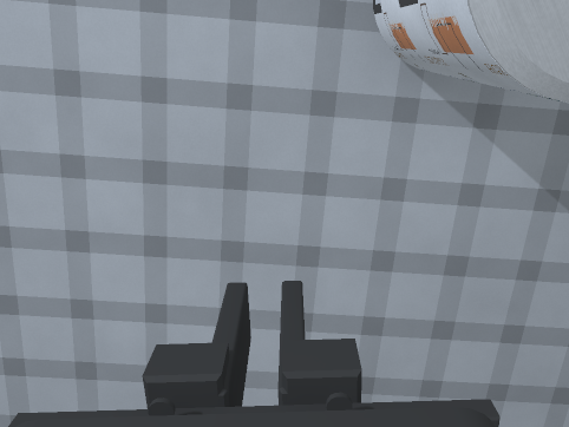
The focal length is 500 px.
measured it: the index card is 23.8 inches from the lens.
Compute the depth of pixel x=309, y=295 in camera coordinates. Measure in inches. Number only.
10.4
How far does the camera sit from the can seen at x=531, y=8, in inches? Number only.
4.1
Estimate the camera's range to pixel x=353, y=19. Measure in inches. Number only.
8.6
